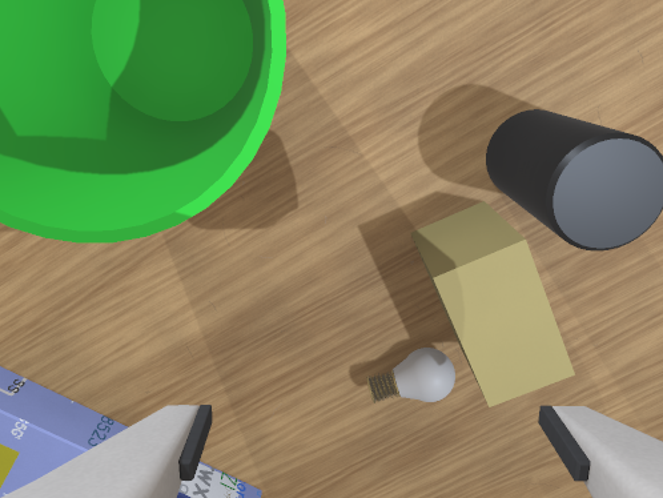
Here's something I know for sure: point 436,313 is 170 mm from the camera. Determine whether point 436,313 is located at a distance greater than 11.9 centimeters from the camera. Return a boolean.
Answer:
true
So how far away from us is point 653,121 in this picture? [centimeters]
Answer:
15.1
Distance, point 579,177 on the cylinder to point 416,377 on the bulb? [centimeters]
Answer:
7.8
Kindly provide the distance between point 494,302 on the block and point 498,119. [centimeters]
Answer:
5.2
